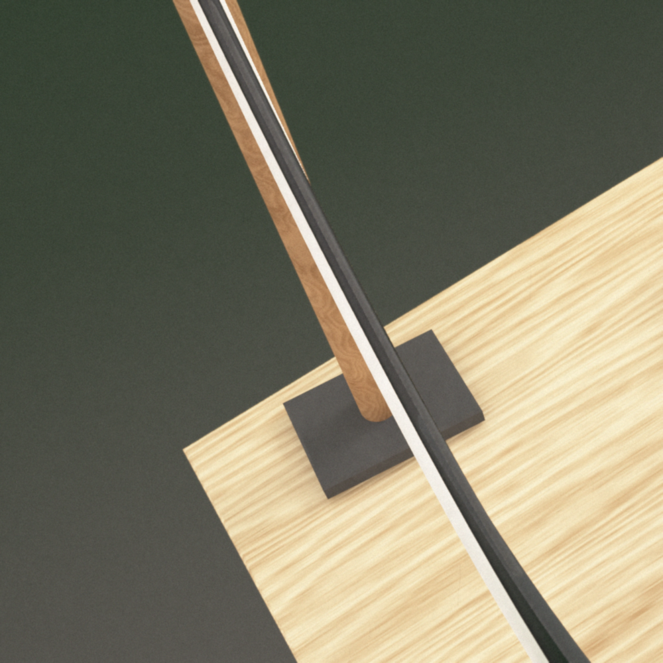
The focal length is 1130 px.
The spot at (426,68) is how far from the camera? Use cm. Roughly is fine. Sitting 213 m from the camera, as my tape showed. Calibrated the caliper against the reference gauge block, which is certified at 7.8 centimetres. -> I think there's been a mix-up: it looks like 213 centimetres, not 213 m.
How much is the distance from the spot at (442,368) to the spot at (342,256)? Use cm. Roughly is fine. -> 30 centimetres
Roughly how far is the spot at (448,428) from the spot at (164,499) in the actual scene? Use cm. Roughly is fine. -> 107 centimetres
